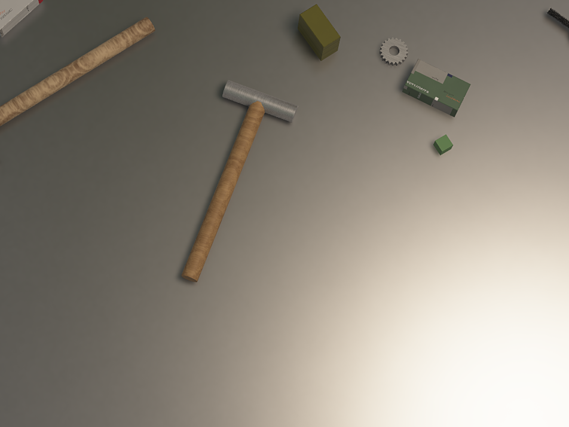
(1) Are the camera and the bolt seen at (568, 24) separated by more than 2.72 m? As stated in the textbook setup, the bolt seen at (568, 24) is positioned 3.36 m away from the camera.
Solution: Yes.
